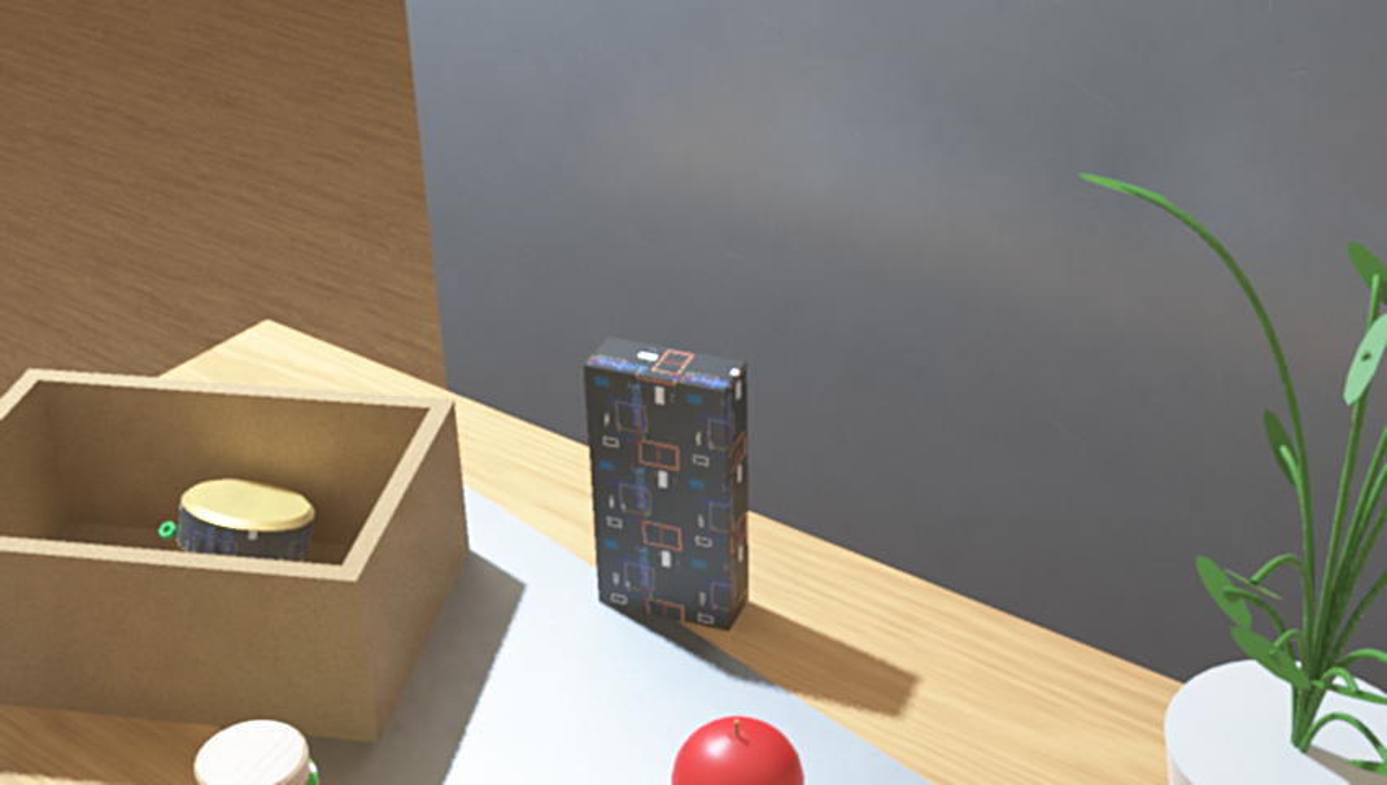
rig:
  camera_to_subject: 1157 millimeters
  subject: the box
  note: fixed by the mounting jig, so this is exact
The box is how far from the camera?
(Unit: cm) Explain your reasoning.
Distance = 115.7 cm (your figure)
No estimate is needed, so the answer is 115.7 cm.
